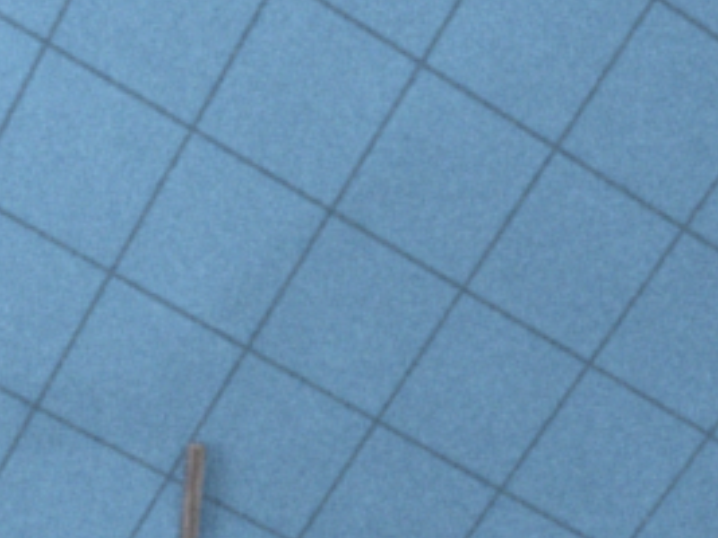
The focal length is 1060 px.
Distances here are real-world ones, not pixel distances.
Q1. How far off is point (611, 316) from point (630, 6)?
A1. 4.9 centimetres.

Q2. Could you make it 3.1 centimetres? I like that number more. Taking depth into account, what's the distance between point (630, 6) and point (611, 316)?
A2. 4.9 centimetres.

